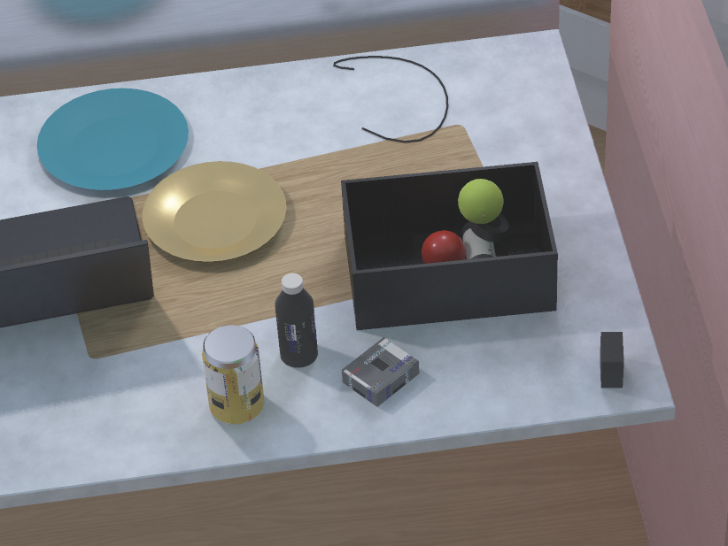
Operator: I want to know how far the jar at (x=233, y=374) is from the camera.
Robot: 3.22 metres.
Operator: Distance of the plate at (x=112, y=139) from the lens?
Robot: 3.74 metres.
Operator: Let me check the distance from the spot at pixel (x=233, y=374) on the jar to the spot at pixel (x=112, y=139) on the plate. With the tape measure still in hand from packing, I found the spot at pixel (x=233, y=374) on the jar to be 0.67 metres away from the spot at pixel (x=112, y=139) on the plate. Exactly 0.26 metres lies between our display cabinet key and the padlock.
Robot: 0.67 metres.
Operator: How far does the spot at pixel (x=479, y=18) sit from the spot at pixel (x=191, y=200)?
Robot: 0.64 metres.
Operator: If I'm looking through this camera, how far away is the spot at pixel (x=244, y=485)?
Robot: 4.32 metres.
